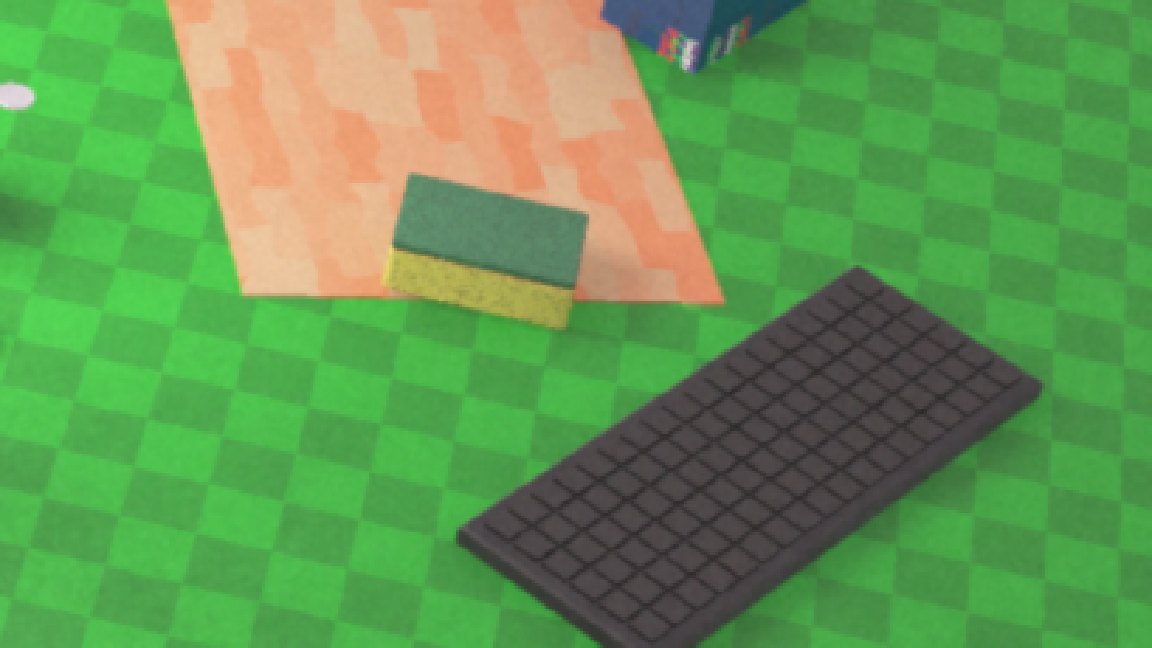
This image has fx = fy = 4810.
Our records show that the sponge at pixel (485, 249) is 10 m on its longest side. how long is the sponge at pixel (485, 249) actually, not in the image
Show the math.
10 m can't be right, so I'll go by the picture.
Distance from the camera: about 263.1 cm
Opposite edges: (394, 229), (578, 272)
Size in the image = sqrt((578 - 394)^2 + (272 - 229)^2) = 189 px
True size = distance from the camera * size in the image / focal length = 263.1 * 189 / 4810 = 10.3 cm
